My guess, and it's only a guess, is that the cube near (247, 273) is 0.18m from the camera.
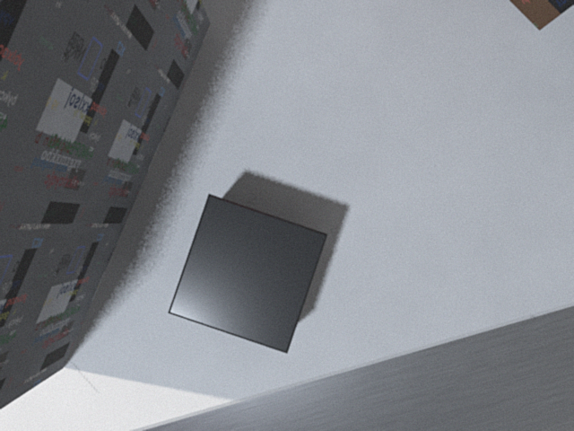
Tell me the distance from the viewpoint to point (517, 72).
0.271m
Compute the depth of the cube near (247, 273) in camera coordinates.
0.225m
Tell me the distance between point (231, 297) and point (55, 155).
0.085m
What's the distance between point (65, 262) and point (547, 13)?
0.209m
